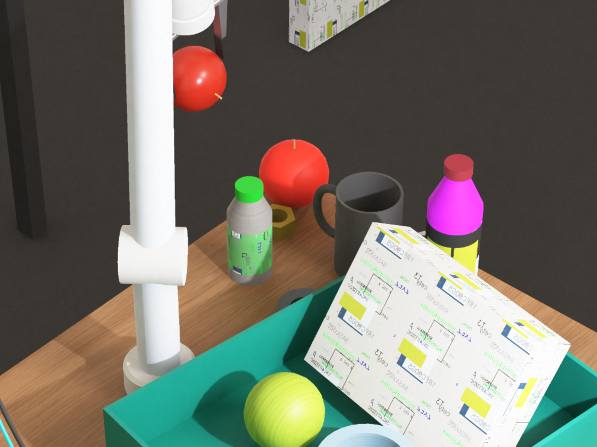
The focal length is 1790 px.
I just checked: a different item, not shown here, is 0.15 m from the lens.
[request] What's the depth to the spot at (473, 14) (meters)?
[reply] 3.86 m.
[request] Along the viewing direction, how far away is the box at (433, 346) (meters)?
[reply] 1.71 m.
